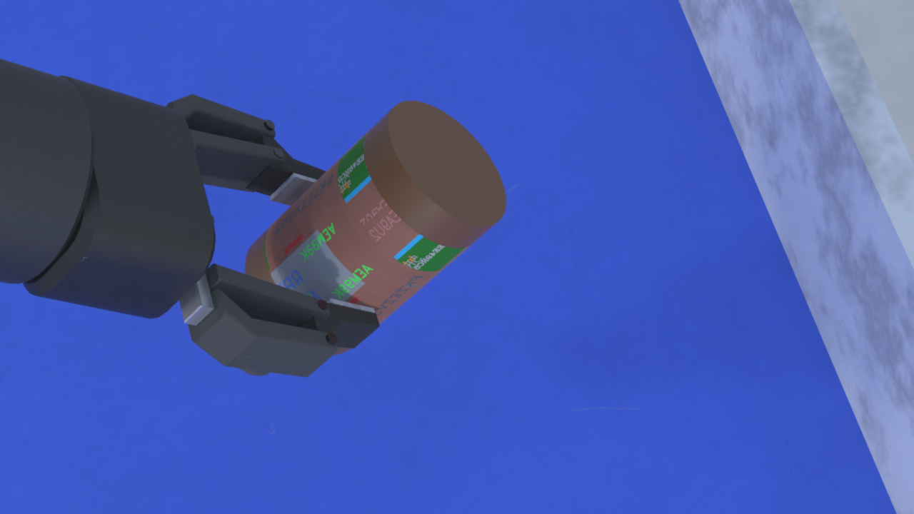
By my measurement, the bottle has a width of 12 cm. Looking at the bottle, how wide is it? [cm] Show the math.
True span = 12.0 cm (as stated)
Answer: 12.0 cm
